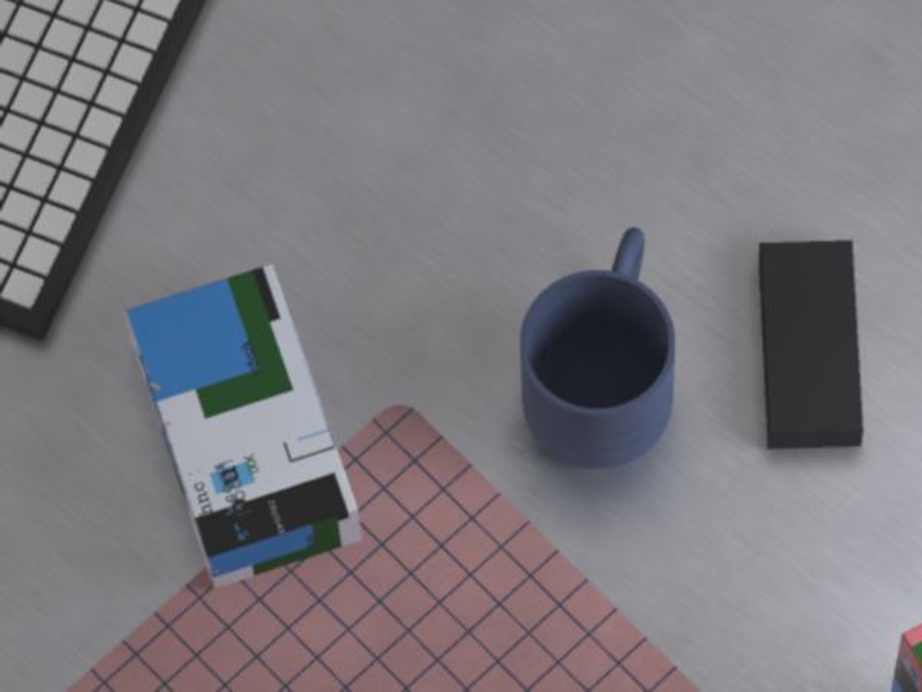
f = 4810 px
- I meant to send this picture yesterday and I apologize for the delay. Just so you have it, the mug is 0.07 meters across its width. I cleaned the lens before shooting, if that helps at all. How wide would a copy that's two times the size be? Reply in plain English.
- It works out to 0.14 meters.
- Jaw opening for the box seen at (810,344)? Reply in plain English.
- 0.04 meters
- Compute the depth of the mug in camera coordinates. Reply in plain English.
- Depth: 2.23 meters.
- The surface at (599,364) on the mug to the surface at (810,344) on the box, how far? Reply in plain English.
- Straight line: 0.1 meters.
